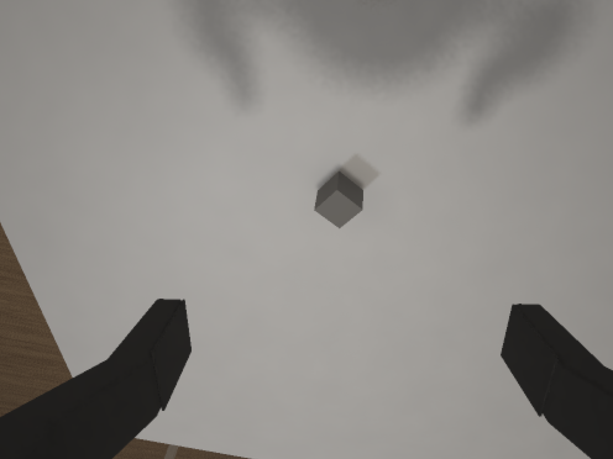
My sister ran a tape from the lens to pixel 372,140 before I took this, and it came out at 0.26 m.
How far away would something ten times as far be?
2.6 m
